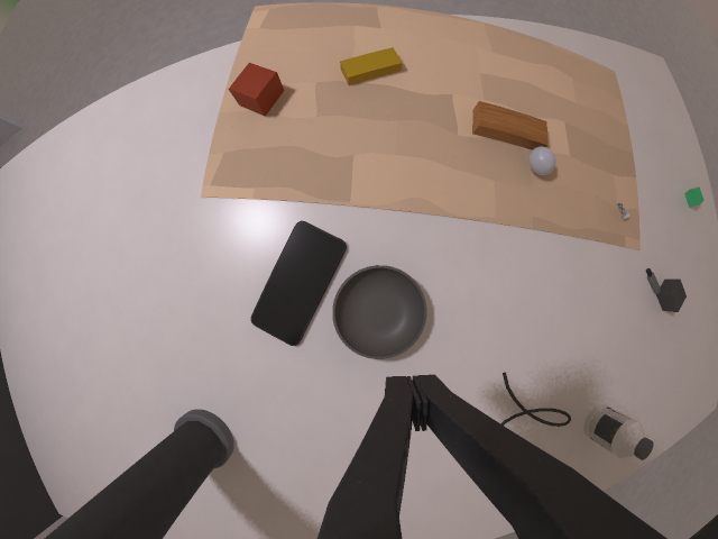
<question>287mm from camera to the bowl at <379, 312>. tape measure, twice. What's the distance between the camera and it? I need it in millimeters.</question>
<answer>287mm</answer>
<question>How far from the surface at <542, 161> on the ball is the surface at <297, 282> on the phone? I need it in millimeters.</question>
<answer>264mm</answer>
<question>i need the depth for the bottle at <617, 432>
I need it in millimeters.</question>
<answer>228mm</answer>
